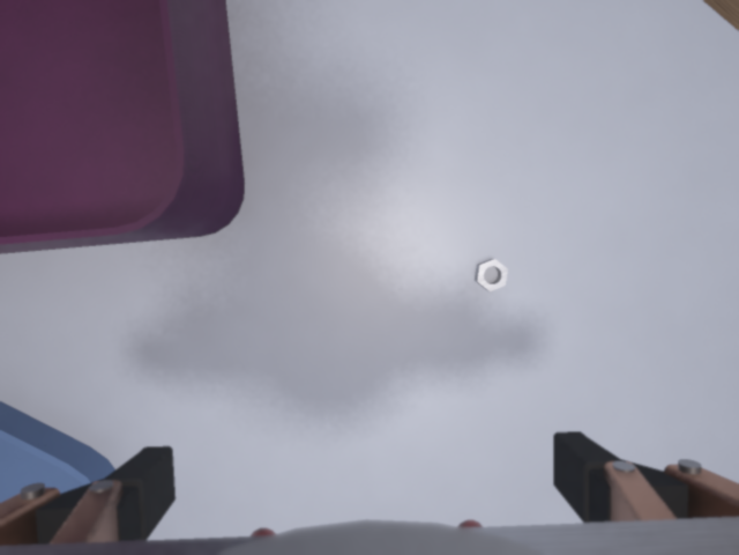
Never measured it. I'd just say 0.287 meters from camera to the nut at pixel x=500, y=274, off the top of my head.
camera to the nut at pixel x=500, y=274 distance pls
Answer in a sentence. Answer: The range from the camera to the nut at pixel x=500, y=274 is 0.226 meters.
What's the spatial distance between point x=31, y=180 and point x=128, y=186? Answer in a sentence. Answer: The distance from point x=31, y=180 to point x=128, y=186 is 0.042 meters.
